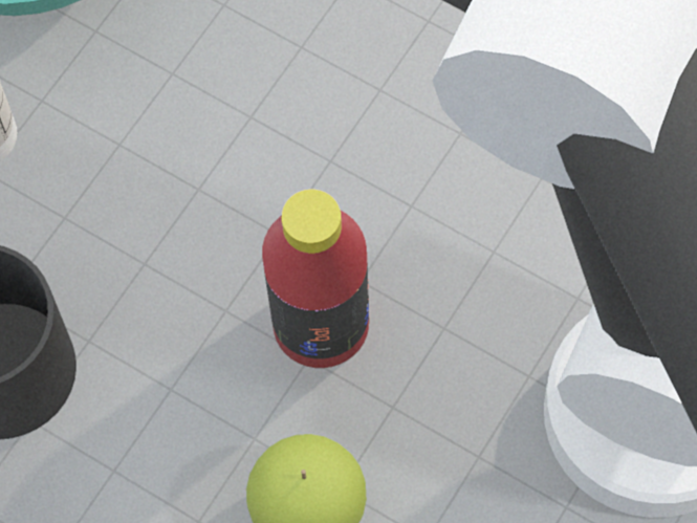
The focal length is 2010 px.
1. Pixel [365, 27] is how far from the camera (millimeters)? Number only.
1235
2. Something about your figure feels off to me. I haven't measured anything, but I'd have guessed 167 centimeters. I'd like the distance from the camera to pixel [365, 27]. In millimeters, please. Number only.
1235
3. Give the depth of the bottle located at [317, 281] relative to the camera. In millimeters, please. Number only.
1045
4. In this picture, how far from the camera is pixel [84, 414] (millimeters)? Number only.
1138
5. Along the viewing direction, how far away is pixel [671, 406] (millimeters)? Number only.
966
